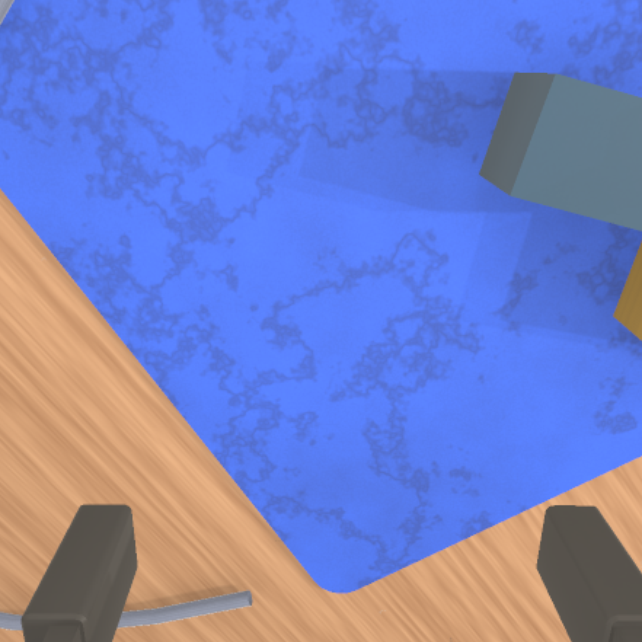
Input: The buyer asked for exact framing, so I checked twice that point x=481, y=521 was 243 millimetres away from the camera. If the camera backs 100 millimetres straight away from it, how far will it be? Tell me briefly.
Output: Going by the figure you gave, it's 343 millimetres.
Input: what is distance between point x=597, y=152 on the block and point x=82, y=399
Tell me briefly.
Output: I get 180 millimetres.
